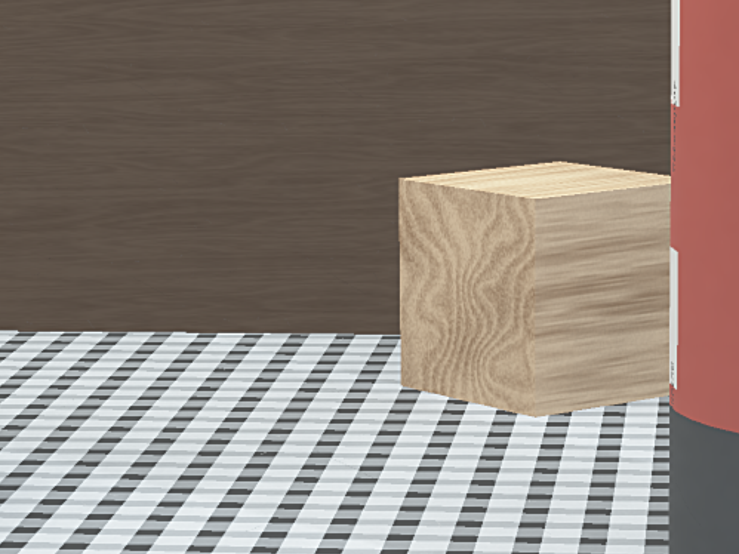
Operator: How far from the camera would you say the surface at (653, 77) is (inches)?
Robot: around 144.9 inches
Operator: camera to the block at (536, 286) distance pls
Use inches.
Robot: around 31.2 inches
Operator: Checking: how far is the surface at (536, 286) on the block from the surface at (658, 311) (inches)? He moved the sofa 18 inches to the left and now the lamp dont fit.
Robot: around 1.7 inches
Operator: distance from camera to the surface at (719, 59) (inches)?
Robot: around 22.6 inches
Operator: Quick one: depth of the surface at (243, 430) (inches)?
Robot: around 30.9 inches
